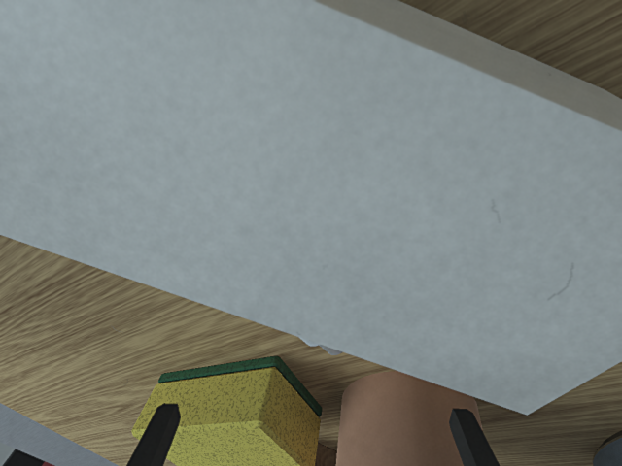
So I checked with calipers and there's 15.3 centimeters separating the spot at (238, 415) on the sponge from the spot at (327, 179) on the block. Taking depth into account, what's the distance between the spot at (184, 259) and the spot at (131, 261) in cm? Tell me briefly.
It comes to 1.1 centimetres.
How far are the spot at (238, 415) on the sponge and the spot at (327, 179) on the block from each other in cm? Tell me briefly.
15.3 centimetres
